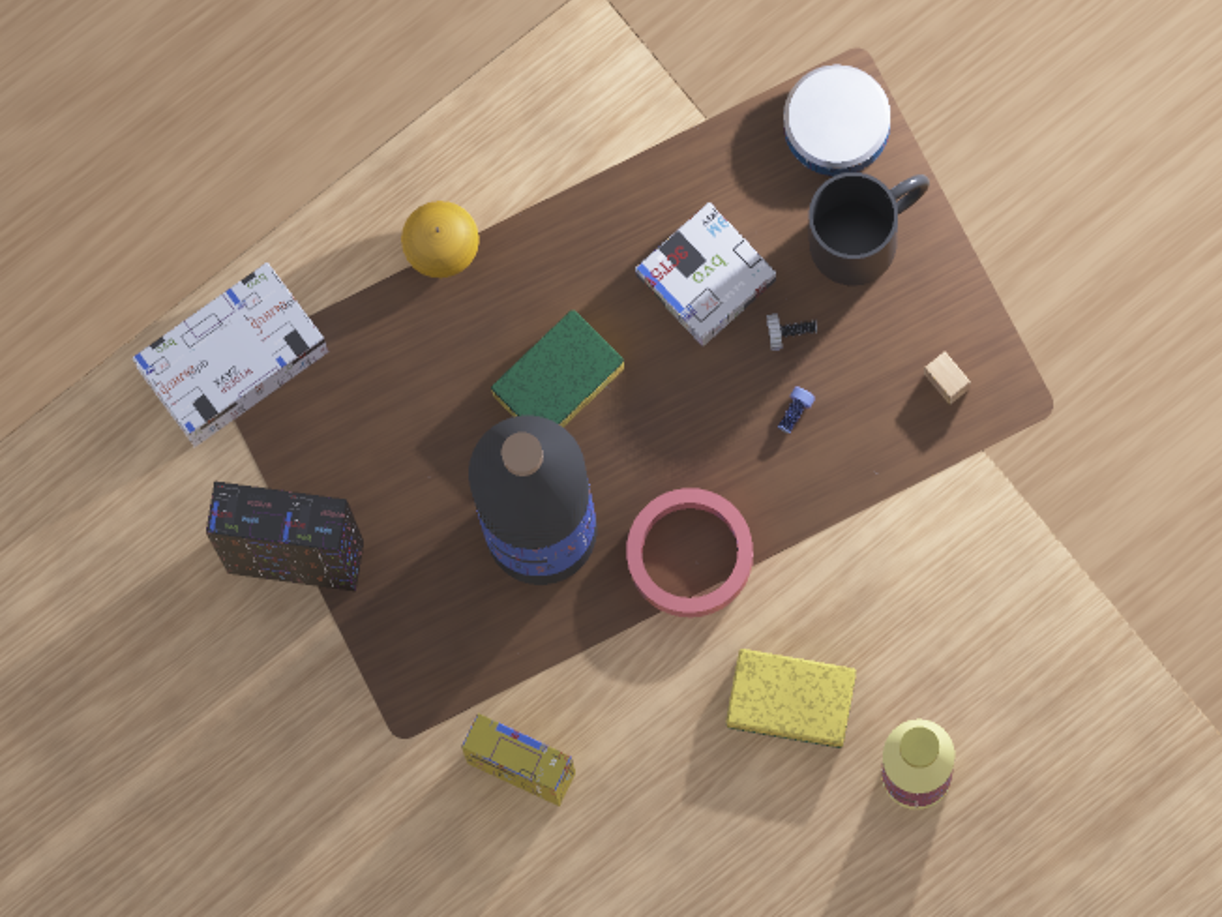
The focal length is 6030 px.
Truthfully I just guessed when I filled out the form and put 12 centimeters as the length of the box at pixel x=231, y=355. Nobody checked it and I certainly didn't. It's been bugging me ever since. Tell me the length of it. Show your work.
Depth ≈ 473.3 cm
Edge pixels: (163, 402), (299, 305)
Span in the image = √((299 − 163)² + (402 − 305)²) = 167 px
Real span = depth × span in the image / focal length = 473.3 × 167 / 6030 = 13.1 cm
